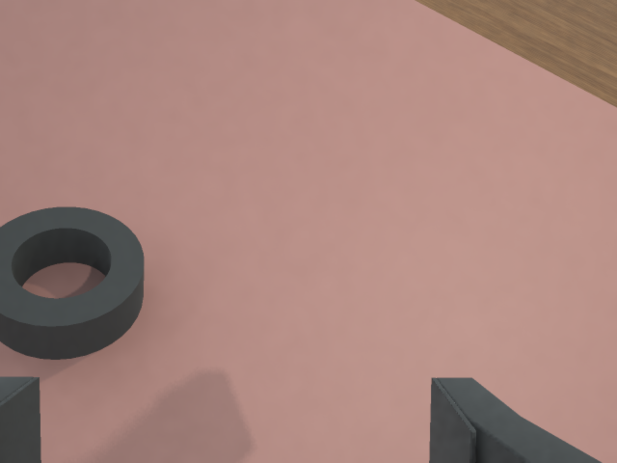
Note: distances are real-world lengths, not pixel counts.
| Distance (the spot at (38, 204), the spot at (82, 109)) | 6.9 cm |
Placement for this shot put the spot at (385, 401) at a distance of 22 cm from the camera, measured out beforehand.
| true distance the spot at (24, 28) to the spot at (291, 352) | 24.6 cm |
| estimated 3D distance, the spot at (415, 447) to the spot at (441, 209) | 12.9 cm |
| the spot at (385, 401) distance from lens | 22 cm |
